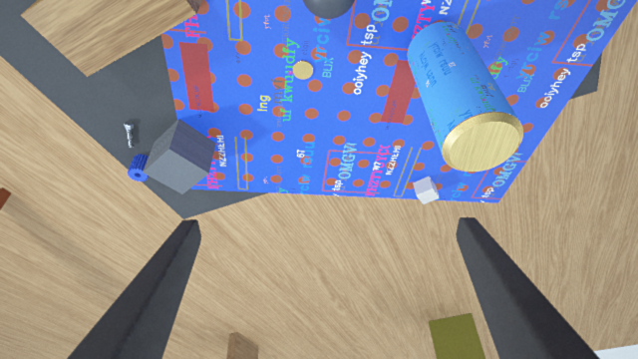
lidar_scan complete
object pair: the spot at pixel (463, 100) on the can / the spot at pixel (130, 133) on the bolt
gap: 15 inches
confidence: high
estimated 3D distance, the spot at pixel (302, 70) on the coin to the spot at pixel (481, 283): 14.2 inches
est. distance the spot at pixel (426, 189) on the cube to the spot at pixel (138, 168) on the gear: 15 inches
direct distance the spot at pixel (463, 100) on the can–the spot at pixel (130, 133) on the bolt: 15 inches
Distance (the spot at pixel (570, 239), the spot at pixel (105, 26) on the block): 121.3 inches
